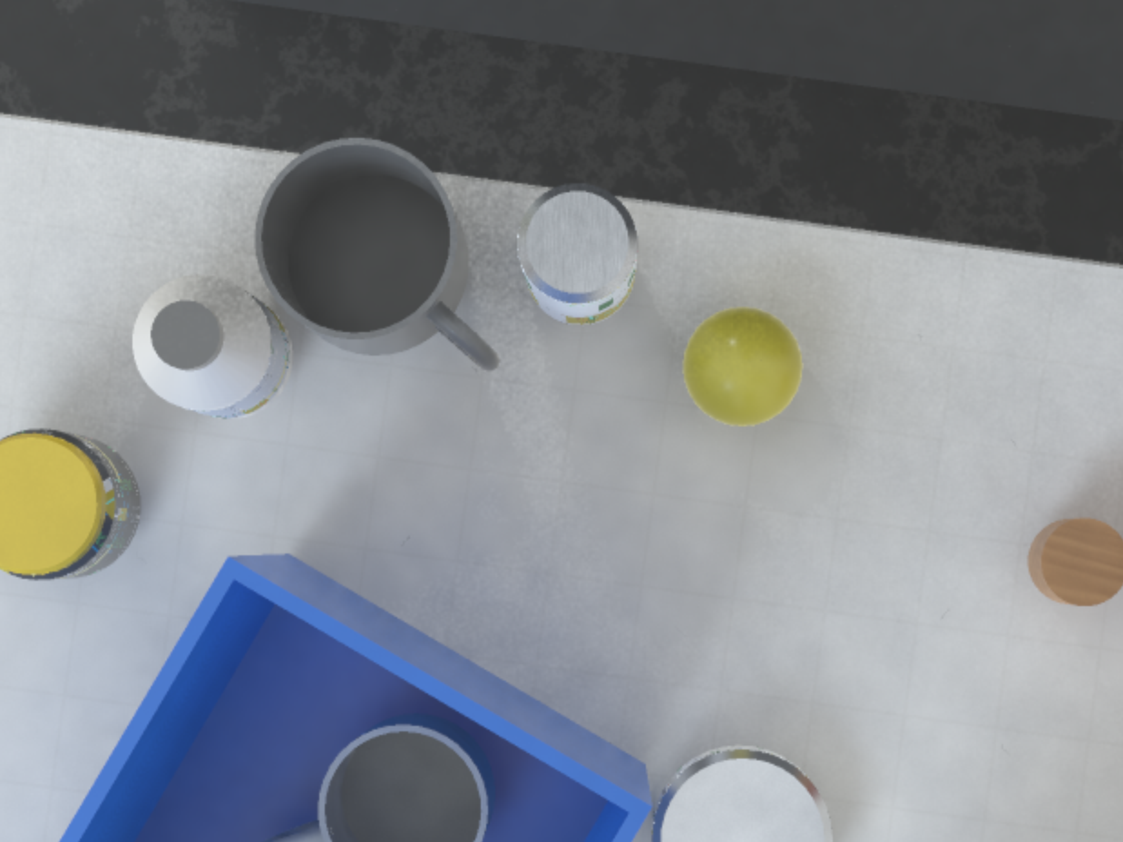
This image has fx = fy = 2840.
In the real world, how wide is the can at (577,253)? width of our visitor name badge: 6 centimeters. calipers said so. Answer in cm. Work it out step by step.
Depth ≈ 124.4 cm
Edge pixels: (519, 254), (635, 254)
Apparent size = 635 - 519 = 116 px
Physical size = depth · apparent size / focal length = 124.4 · 116 / 2840 = 5.1 cm
